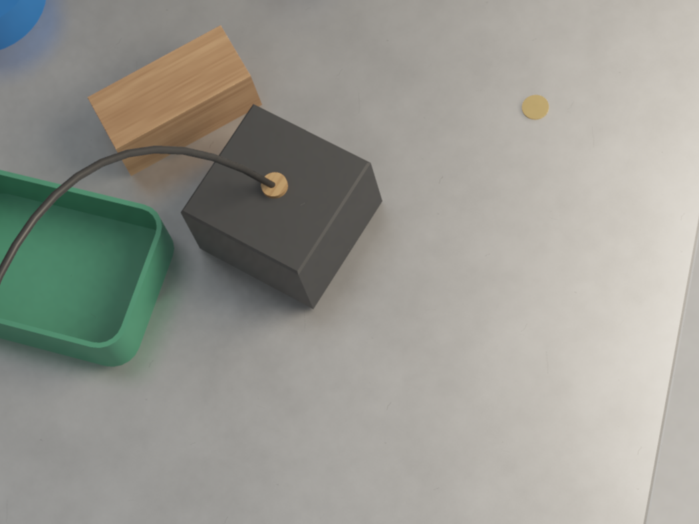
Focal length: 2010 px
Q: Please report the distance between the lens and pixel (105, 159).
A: The camera sees pixel (105, 159) at a depth of 4.8 feet.
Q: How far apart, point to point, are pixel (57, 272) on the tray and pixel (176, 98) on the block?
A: Between pixel (57, 272) on the tray and pixel (176, 98) on the block, the distance is 0.6 feet.
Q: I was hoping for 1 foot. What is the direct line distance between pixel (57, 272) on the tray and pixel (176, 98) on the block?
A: The direct distance between pixel (57, 272) on the tray and pixel (176, 98) on the block works out to 0.6 feet.
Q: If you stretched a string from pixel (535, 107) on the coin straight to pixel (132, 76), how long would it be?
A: From pixel (535, 107) on the coin to pixel (132, 76) it is 1.2 feet.
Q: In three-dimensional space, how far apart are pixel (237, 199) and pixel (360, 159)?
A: The vector from pixel (237, 199) to pixel (360, 159) has a length of 0.4 feet.
